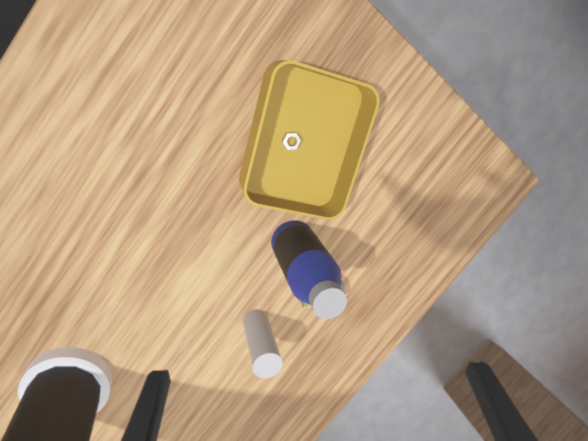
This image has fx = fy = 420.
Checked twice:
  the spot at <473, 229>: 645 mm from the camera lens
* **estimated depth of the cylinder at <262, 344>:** 528 mm
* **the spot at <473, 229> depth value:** 645 mm
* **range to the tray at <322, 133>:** 531 mm
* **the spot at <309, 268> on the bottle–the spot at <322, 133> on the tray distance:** 180 mm
